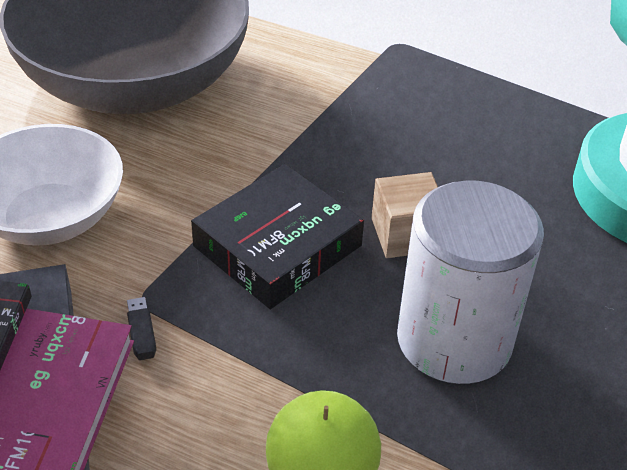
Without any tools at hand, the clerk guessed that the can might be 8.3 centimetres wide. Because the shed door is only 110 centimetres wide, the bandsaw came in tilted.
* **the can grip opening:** 7.2 centimetres
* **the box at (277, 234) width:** 9.2 centimetres
